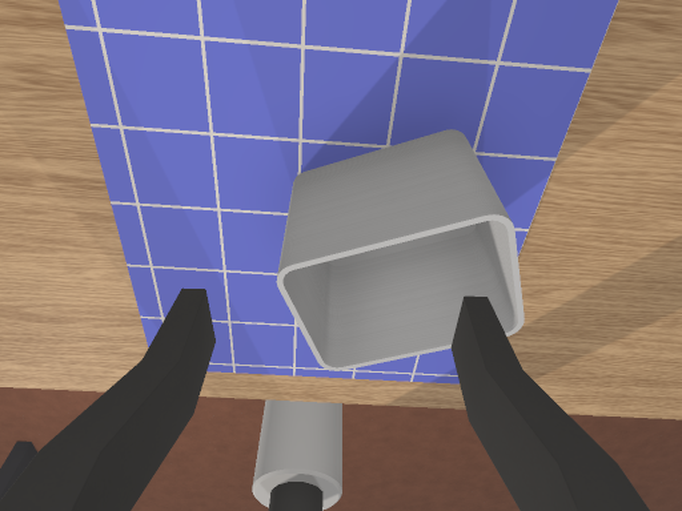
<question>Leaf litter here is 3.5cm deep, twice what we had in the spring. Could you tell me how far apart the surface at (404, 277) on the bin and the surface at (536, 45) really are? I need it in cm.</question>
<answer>approx. 13.9cm</answer>
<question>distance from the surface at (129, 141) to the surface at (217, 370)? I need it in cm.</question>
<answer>approx. 19.7cm</answer>
